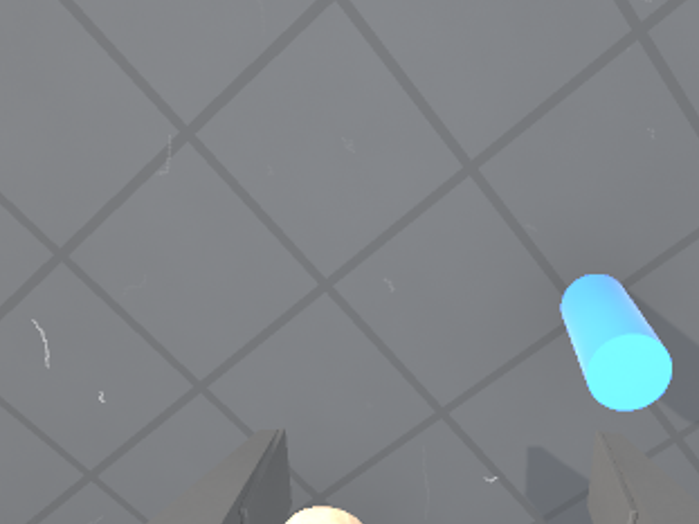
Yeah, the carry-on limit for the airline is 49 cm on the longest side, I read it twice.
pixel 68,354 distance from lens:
23.2 cm
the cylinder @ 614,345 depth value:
14.6 cm
